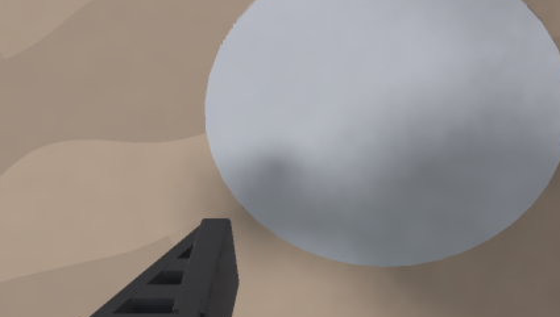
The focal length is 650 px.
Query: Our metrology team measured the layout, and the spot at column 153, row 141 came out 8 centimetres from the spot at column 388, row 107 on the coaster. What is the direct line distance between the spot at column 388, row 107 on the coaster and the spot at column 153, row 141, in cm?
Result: 8 centimetres
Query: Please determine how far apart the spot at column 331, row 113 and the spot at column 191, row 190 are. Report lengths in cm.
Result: 6.1 centimetres
